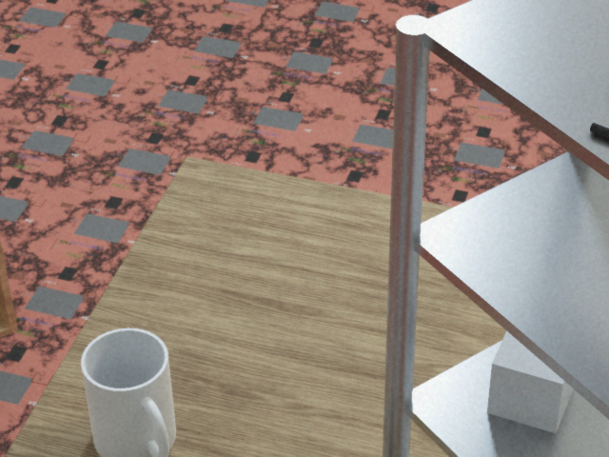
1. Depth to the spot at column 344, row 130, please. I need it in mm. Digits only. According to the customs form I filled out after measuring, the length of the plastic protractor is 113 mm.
2980
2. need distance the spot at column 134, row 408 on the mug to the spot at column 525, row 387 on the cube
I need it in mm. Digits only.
481
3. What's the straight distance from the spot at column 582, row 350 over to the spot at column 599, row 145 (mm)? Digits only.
158
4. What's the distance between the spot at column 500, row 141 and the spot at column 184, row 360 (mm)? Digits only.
1537
